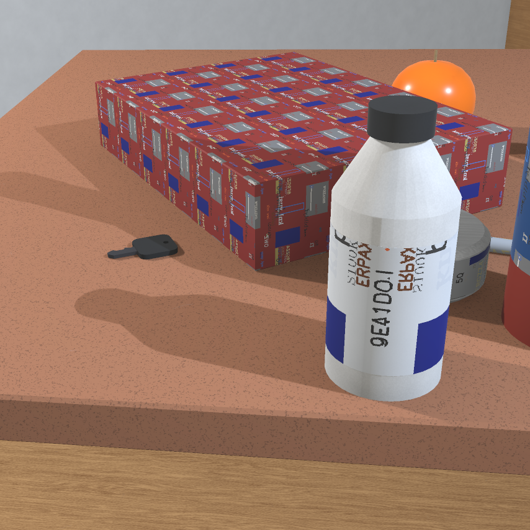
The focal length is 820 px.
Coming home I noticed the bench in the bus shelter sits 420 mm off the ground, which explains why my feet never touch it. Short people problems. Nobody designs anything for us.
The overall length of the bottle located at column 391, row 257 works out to 146 mm.
